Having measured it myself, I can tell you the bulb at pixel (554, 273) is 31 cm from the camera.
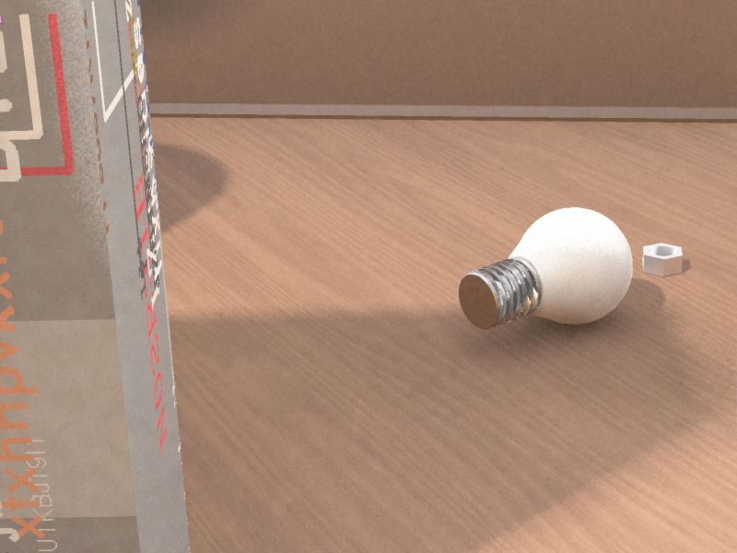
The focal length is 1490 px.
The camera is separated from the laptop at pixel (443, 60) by 45 cm.
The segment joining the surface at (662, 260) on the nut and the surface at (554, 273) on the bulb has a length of 5 cm.
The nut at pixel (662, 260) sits 35 cm from the camera.
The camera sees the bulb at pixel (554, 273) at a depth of 31 cm.
